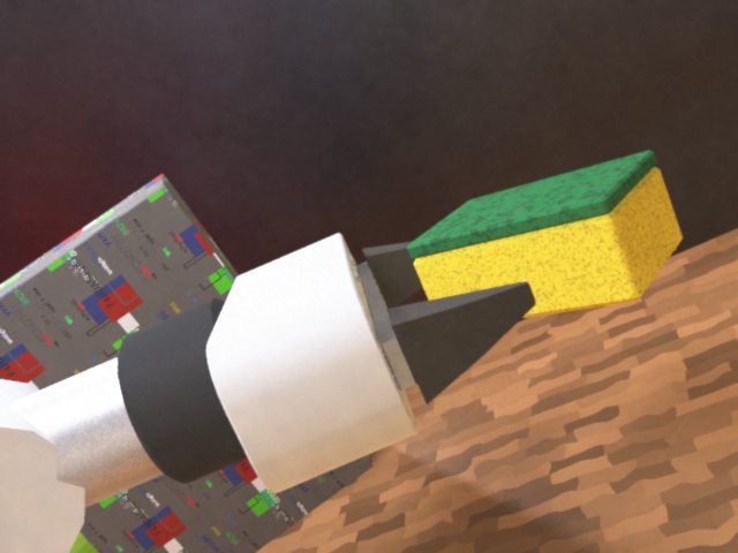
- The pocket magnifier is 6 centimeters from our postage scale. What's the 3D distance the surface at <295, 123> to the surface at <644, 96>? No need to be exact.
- around 30 centimeters
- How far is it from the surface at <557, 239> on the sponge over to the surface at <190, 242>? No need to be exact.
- around 22 centimeters
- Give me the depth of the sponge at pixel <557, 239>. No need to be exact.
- around 28 centimeters
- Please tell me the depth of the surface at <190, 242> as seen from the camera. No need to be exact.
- around 43 centimeters
